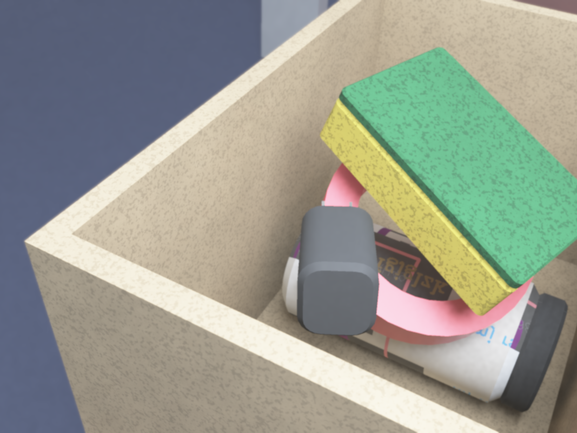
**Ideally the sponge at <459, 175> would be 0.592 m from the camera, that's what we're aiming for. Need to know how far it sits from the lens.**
About 0.272 m

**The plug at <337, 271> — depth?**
About 0.24 m

